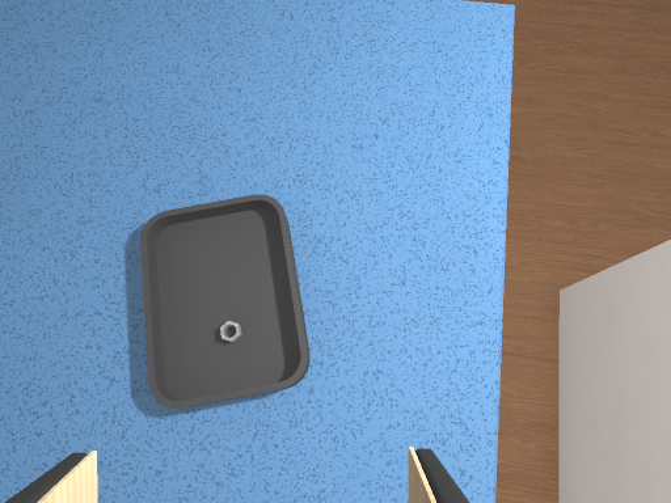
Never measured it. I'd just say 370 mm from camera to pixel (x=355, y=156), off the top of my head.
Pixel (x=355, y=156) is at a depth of 268 mm.
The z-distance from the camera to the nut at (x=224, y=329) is 233 mm.
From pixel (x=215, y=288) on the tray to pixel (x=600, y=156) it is 1123 mm.
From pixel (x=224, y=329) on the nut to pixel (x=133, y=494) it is 90 mm.
